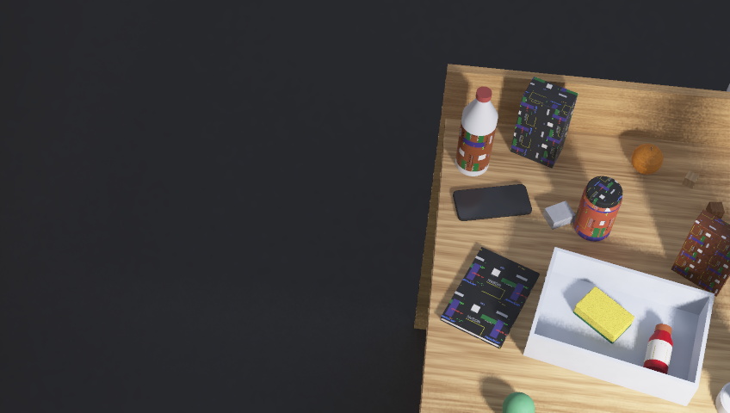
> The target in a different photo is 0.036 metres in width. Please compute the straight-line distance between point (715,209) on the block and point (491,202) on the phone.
0.44 metres
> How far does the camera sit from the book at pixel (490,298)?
1.99 metres
